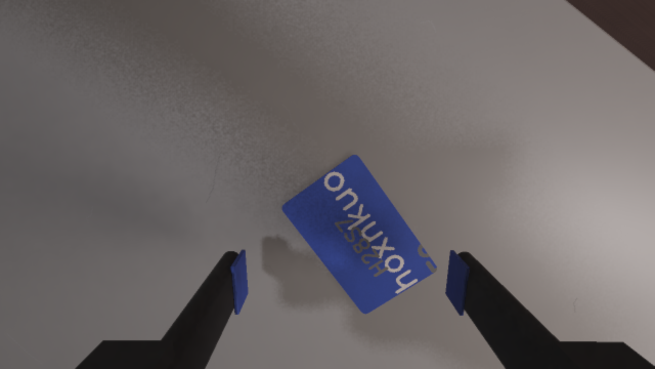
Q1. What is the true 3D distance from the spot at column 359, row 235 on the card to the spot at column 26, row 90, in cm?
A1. approx. 20.3 cm

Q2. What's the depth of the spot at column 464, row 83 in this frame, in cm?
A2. approx. 15.3 cm

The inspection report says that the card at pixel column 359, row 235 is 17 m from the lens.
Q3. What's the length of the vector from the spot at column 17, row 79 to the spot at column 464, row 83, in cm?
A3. approx. 24.2 cm

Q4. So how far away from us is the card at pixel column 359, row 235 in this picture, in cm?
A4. 17 m can't be right. It looks like about 17 cm.

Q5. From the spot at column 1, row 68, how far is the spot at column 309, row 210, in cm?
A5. approx. 18.5 cm

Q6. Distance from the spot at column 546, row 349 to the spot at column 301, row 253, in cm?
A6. approx. 12.1 cm

